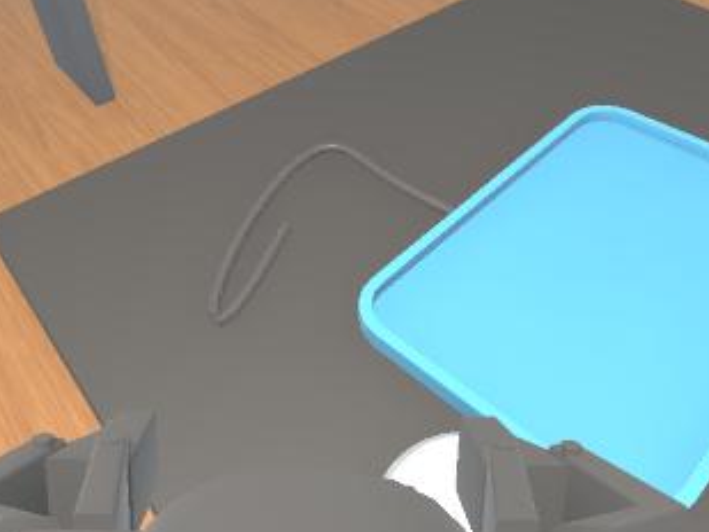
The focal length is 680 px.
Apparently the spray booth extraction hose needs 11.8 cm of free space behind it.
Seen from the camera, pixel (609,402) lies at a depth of 34.7 cm.
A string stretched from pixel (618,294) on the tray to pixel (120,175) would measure 34 cm.
